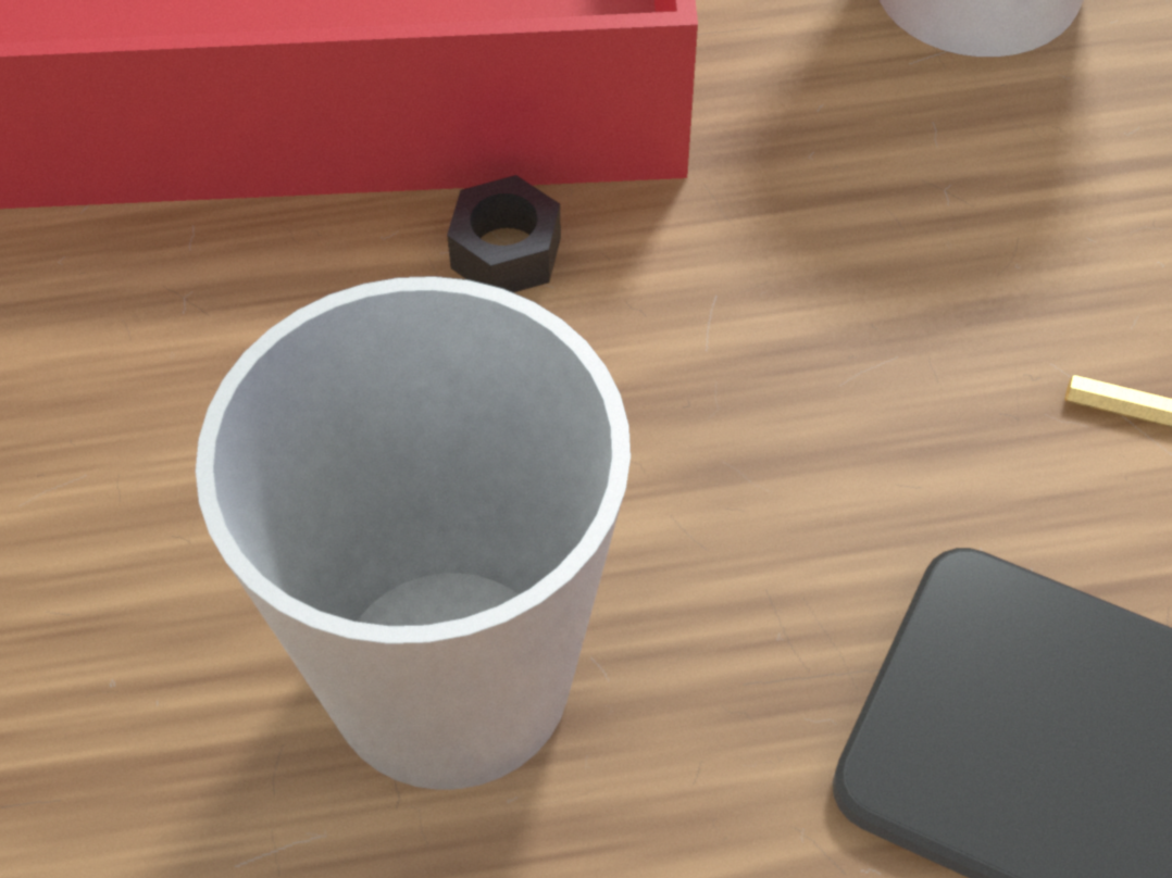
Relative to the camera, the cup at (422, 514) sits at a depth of 377 mm.
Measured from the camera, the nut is 446 mm away.
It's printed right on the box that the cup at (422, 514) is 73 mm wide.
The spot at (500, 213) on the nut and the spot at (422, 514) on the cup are 103 mm apart.
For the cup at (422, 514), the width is 73 mm.
